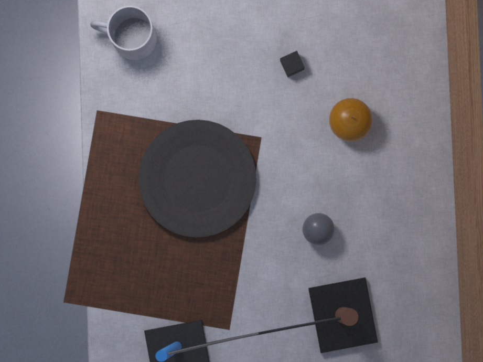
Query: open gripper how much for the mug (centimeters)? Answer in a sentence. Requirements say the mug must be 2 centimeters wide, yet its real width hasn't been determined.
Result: The width across the mug works out to 10 centimeters.
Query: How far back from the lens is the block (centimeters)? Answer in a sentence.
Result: The scene depth at the block is 273 centimeters.
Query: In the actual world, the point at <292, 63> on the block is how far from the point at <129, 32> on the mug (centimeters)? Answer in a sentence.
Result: In the real scene, the point at <292, 63> on the block and the point at <129, 32> on the mug are separated by 31 centimeters, point to point.
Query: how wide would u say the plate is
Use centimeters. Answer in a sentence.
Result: The plate has a width of 21 centimeters.
